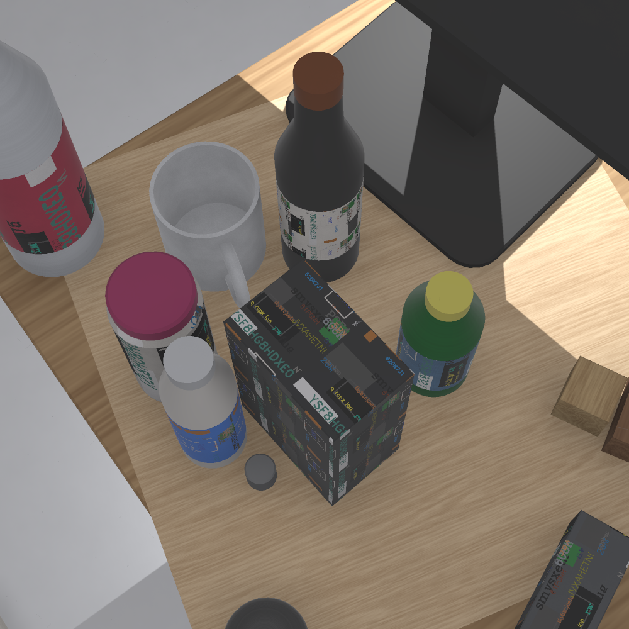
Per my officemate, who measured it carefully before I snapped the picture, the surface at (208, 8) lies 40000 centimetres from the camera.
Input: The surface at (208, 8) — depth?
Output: Roughly 194.5 centimetres. The 40000 centimetres figure must have the wrong number or unit.
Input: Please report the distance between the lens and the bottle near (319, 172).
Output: approx. 70.7 centimetres
